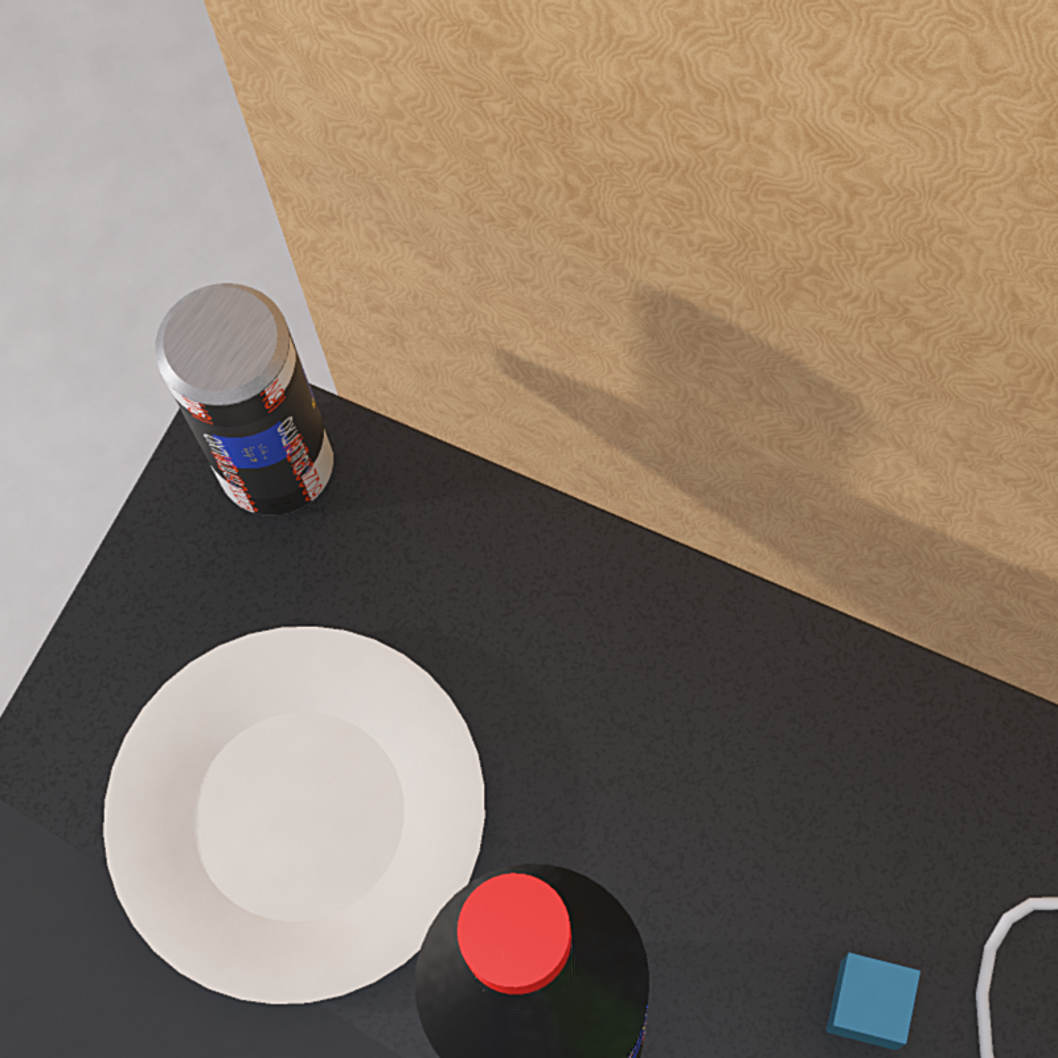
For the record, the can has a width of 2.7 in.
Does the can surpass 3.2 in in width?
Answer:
no
